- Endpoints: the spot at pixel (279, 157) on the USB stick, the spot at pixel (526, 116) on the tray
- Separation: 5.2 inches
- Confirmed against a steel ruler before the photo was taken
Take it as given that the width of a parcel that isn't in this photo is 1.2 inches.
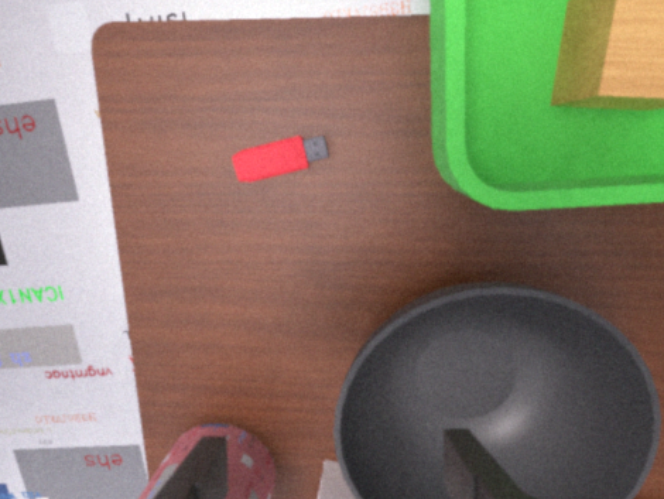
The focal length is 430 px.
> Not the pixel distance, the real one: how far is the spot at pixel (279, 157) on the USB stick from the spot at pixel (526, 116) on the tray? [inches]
5.2 inches.
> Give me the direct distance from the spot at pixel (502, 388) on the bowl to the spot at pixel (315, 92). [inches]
Approx. 8.1 inches.
